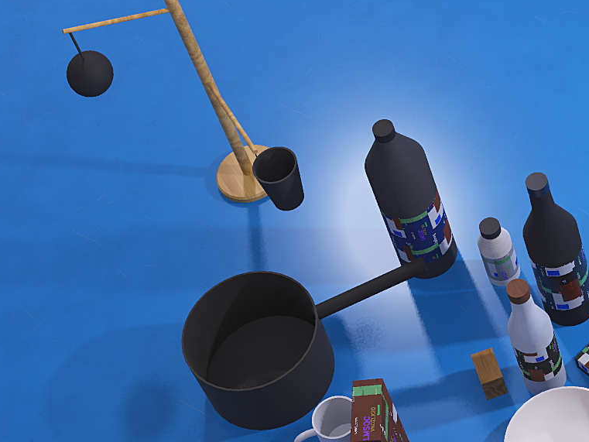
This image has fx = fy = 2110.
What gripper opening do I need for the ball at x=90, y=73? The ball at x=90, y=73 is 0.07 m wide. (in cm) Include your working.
Actual size = 7.0 cm (your figure)
No estimate is needed, so the answer is 7.0 cm.
